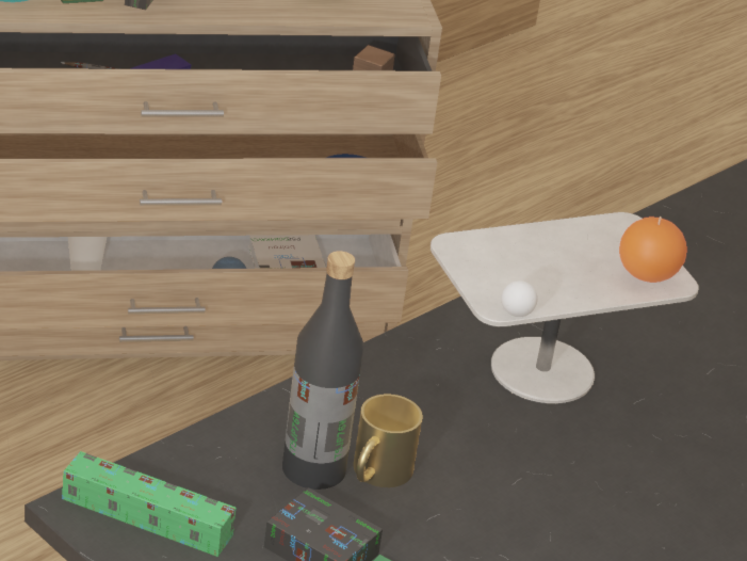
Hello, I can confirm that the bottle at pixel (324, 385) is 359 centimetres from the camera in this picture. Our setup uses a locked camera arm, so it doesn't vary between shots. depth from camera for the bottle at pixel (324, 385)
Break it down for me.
Depth = 359.0 cm (as stated)
There's nothing to calculate: the depth is 359.0 cm.
